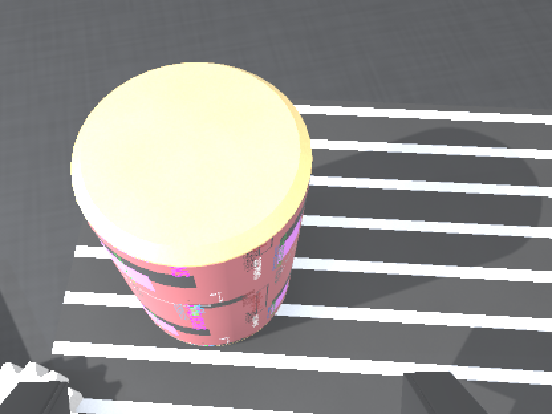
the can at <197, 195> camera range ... 14.4 cm
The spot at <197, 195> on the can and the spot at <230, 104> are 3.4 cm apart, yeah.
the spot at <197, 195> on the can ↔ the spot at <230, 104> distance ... 3.4 cm
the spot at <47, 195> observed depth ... 26.5 cm
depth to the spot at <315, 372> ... 23 cm
